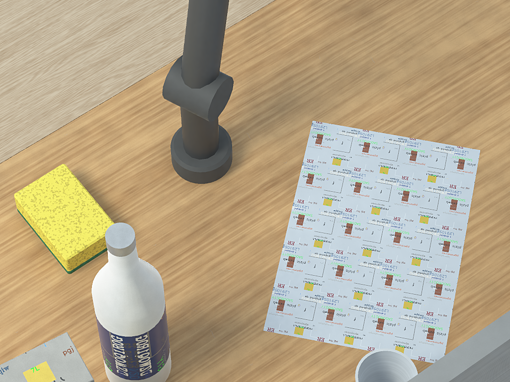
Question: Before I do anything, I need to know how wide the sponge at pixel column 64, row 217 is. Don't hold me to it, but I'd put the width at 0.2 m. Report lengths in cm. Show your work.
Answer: Depth ~ 208.6 cm
Edge pixels: (39, 238), (92, 196)
Span in pixels = sqrt((92 - 39)**2 + (238 - 196)**2) = 68 px
Focal length ~ 1760 px
Actual span = depth * span in pixels / focal length = 208.6 * 68 / 1760 = 8.1 cm
